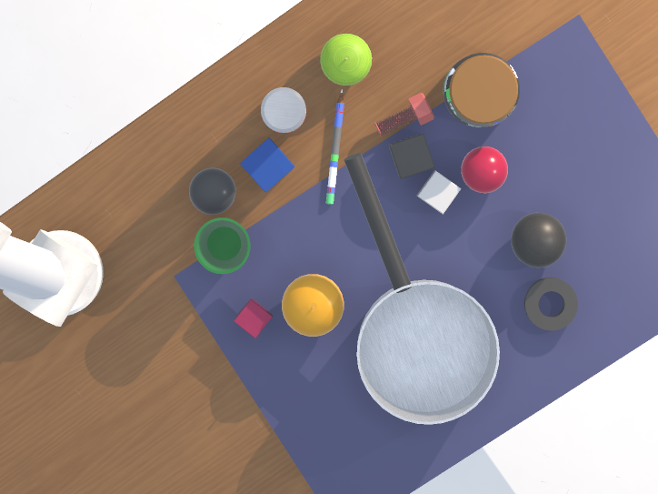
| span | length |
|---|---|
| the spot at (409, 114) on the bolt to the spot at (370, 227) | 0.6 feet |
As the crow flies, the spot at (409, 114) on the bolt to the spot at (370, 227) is 0.6 feet.
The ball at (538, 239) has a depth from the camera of 11.9 feet.
